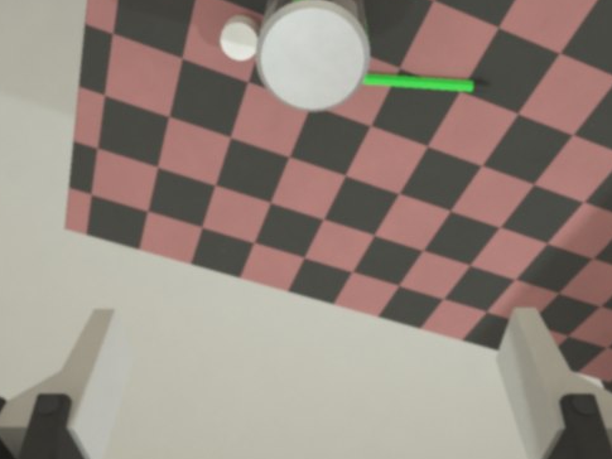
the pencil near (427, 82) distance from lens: 0.465 meters.
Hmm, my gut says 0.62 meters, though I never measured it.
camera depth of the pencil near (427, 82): 0.465 meters.
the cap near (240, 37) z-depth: 0.438 meters.
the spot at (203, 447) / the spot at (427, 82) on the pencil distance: 2.176 meters.
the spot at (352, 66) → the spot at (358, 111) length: 0.141 meters.
